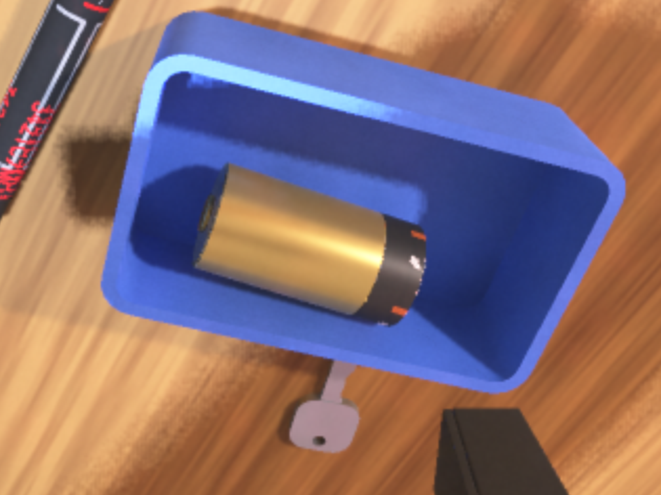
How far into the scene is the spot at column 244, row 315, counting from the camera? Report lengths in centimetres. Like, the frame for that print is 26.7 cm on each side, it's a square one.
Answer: 18.4
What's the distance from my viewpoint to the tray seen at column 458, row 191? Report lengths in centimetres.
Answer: 20.1
